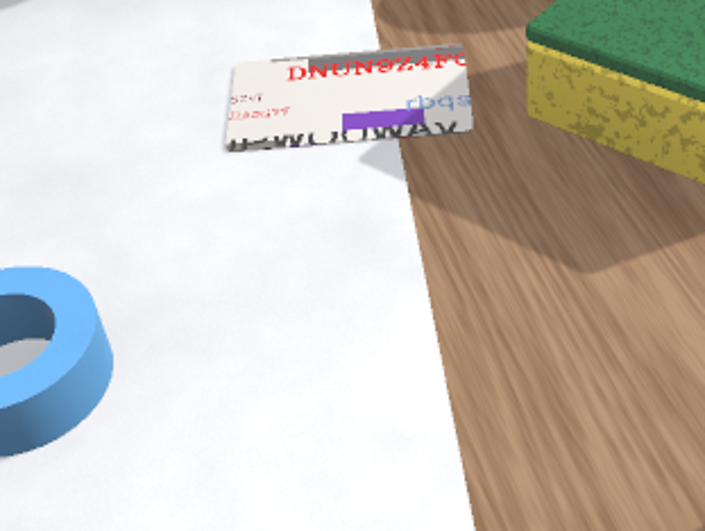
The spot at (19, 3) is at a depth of 19.6 inches.
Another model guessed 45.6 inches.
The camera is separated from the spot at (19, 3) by 19.6 inches.
